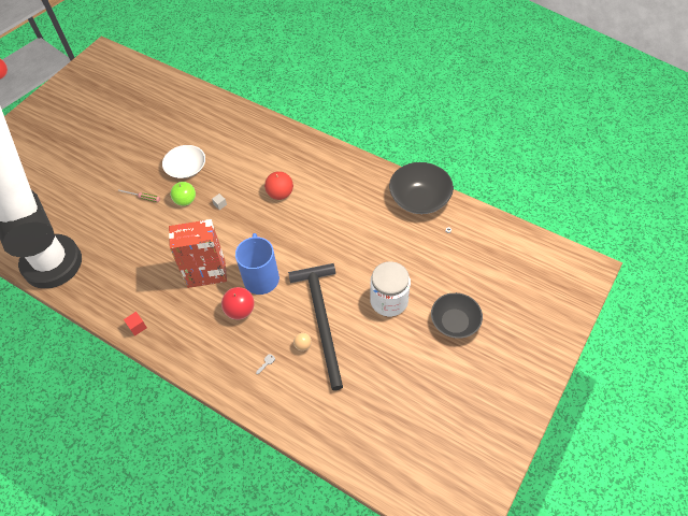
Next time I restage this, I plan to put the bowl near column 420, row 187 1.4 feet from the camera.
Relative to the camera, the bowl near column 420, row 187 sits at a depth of 5.6 feet.
